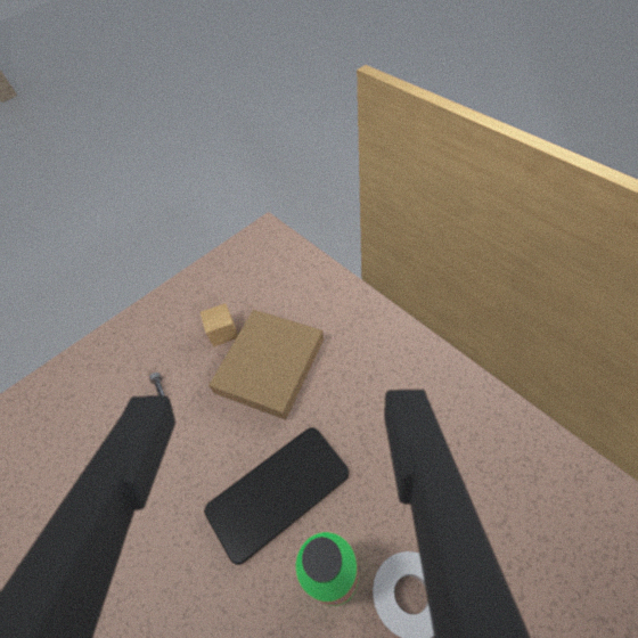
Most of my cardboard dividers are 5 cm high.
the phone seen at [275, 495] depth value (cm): 48.5
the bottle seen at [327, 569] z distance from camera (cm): 33.5
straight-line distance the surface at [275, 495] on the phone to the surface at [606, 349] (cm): 54
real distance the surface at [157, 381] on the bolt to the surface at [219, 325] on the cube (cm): 10.3
